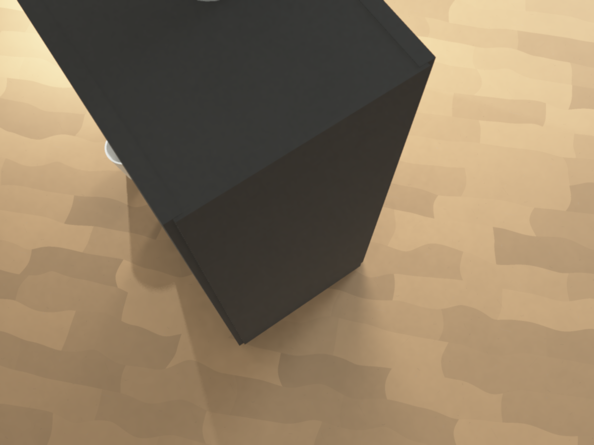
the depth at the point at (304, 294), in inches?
38.2
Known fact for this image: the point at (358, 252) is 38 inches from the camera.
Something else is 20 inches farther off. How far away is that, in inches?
58
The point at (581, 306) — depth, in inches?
41.2
